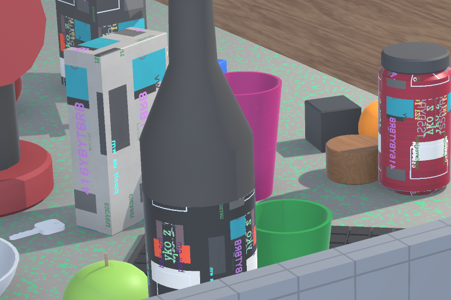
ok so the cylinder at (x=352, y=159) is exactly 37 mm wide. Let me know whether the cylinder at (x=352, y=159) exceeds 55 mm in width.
Nope.
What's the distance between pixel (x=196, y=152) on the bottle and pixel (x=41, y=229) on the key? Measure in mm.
290 mm.
